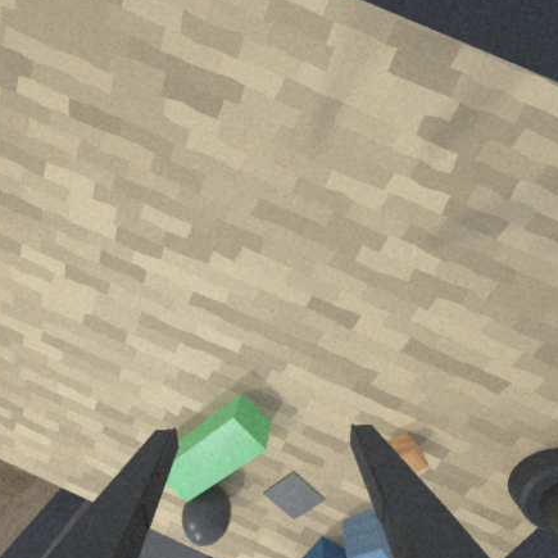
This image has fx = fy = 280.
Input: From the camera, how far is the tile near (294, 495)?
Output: roughly 0.32 m
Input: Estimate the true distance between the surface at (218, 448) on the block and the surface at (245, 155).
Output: roughly 0.281 m
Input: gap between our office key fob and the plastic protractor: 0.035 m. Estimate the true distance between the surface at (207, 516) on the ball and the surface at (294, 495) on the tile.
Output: roughly 0.102 m
